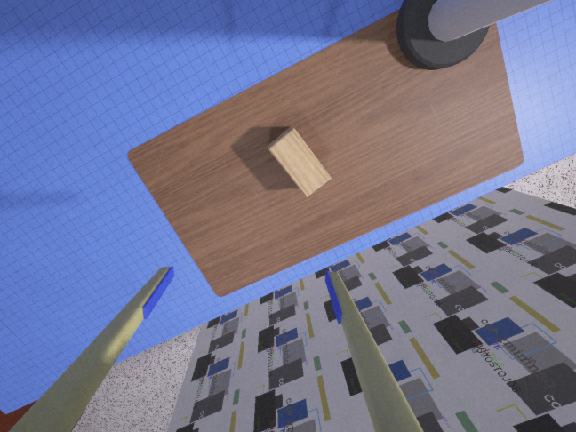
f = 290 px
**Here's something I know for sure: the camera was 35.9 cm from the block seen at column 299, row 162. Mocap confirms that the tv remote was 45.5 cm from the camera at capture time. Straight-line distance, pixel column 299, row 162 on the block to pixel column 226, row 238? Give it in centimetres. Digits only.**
17.3

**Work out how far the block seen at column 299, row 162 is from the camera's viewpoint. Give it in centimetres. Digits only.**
35.9

